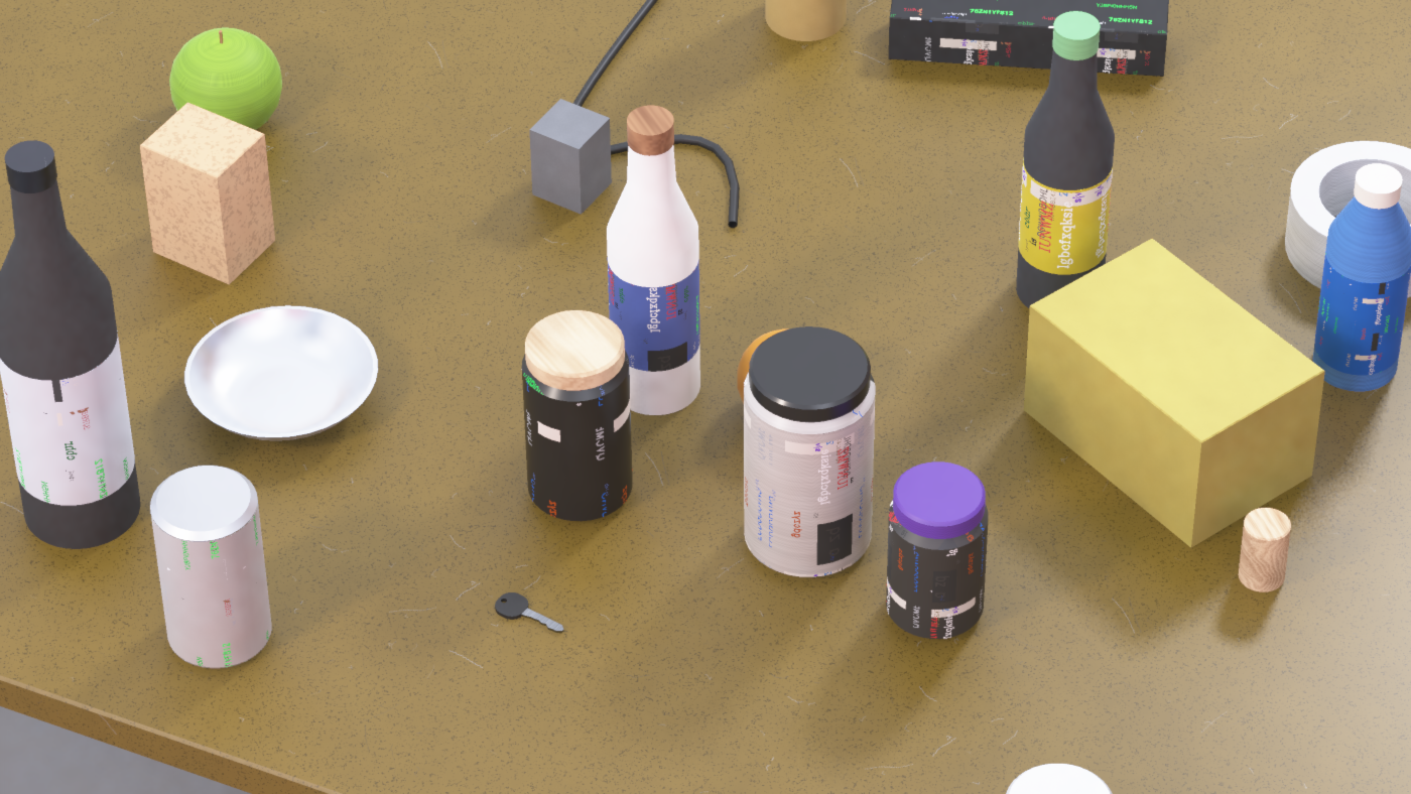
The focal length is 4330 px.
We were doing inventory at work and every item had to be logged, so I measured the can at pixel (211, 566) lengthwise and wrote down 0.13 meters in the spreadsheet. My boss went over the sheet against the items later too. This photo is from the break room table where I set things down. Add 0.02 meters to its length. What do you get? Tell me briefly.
That comes to 0.15 meters.

